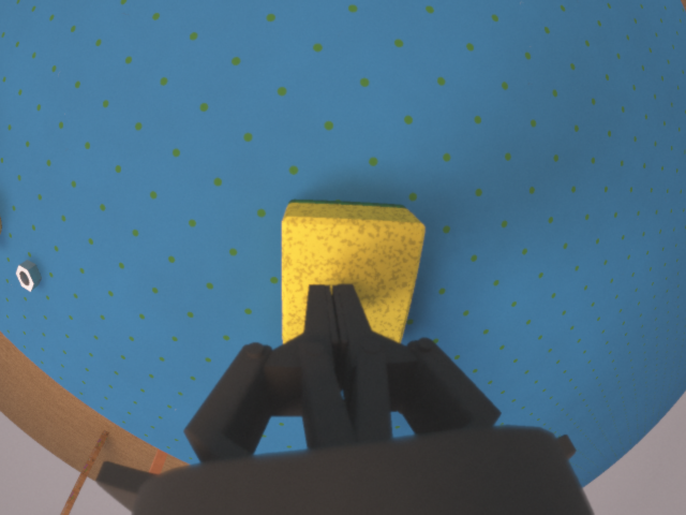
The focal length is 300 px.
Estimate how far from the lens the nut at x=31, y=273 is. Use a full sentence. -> In camera coordinates, the nut at x=31, y=273 has a depth of 13.1 cm.
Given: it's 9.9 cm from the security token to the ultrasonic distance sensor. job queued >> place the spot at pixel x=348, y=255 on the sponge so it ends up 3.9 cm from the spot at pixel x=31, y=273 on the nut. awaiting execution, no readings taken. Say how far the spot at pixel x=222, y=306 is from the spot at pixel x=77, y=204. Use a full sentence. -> The segment joining the spot at pixel x=222, y=306 and the spot at pixel x=77, y=204 has a length of 10.9 cm.
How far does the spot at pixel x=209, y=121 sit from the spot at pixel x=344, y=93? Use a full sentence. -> Between the spot at pixel x=344, y=93 and the spot at pixel x=209, y=121, the distance is 6.3 cm.
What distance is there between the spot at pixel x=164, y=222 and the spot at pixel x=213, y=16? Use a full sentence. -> A string stretched from the spot at pixel x=164, y=222 to the spot at pixel x=213, y=16 would measure 10.7 cm.
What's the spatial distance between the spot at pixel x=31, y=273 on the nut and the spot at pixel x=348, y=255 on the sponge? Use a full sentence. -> The vector from the spot at pixel x=31, y=273 on the nut to the spot at pixel x=348, y=255 on the sponge has a length of 21.8 cm.
